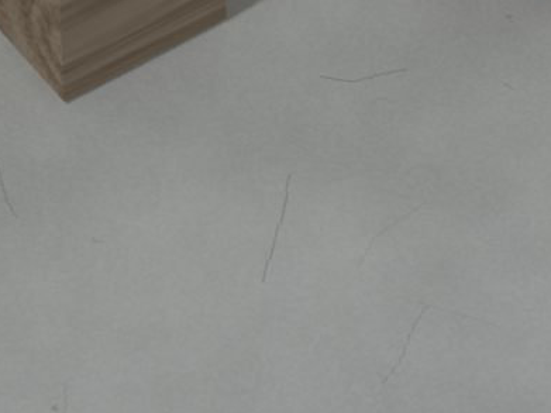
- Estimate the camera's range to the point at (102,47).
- 38.8 centimeters
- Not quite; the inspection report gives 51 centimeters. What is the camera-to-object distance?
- 51 centimeters
